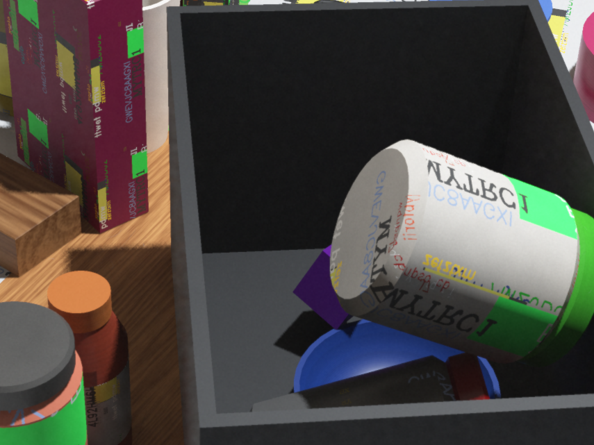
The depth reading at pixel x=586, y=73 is 1.034 meters.
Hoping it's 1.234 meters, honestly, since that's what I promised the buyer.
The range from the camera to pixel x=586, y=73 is 1.034 meters.
